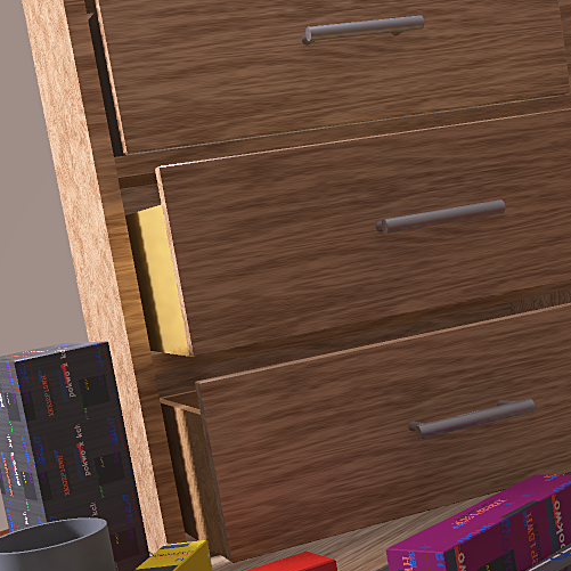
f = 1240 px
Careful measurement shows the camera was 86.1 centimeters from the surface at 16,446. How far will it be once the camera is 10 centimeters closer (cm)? 76.1 centimeters
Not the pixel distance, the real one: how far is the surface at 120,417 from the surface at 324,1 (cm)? 37.8 centimeters
